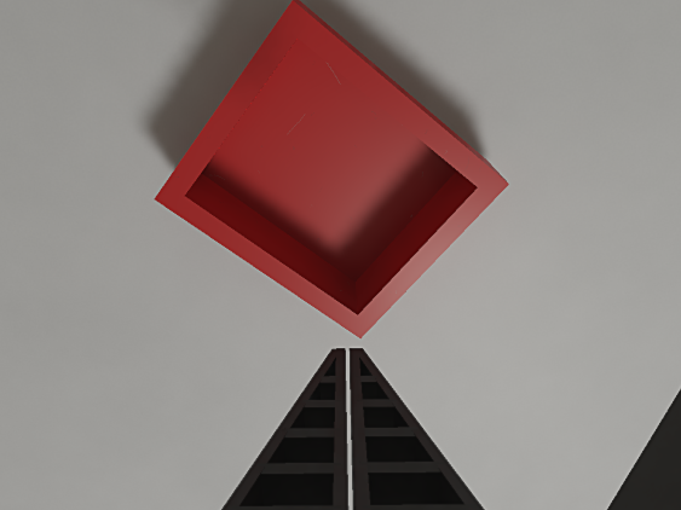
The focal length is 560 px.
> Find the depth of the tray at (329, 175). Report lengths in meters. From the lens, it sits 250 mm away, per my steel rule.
0.25 metres
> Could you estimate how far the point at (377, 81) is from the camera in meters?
about 0.203 metres
